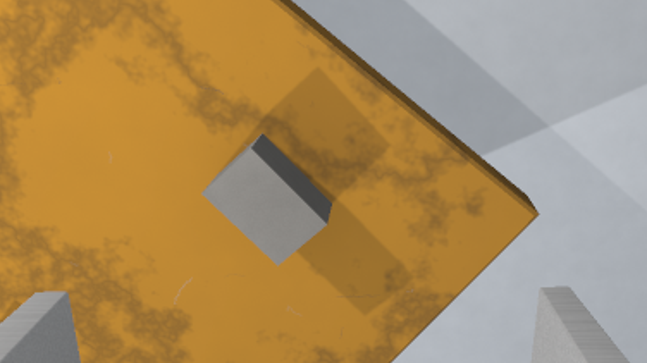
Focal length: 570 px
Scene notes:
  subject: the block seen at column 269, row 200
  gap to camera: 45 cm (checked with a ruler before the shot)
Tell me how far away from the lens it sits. From what you told me, 45 cm.
